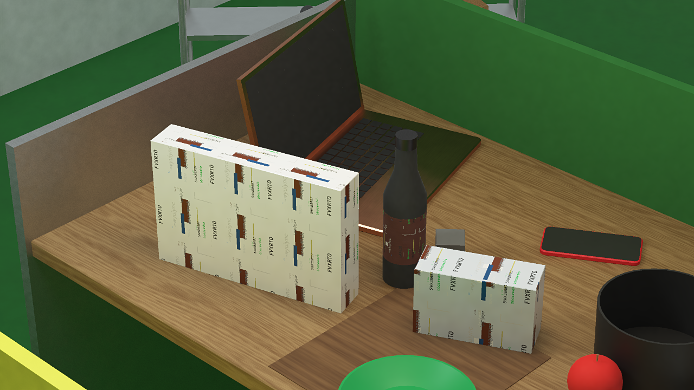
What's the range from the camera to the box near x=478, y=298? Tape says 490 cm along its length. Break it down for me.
490 cm can't be right, so I'll go by the picture.
Actual span ≈ 17.0 cm
Edges: (414, 288), (541, 310)
Span in pixels = √((541 - 414)² + (310 - 288)²) = 129 px
Focal length ≈ 1620 px
Depth = focal length · actual span / span in pixels = 1620 · 17.0 / 129 = 213.5 cm
